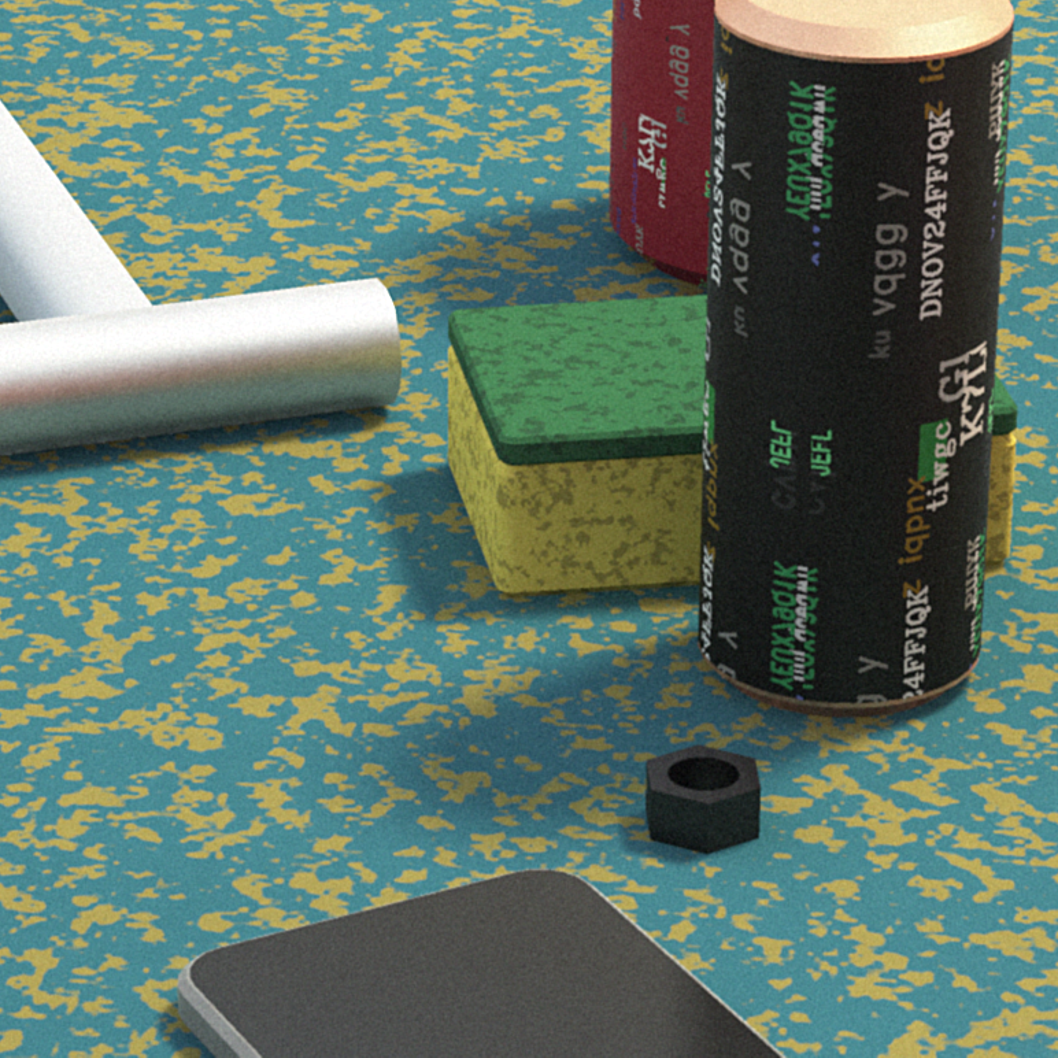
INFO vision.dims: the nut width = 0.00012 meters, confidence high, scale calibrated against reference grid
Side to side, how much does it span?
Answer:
0.00012 meters can't be right. It looks like about 0.02 meters.
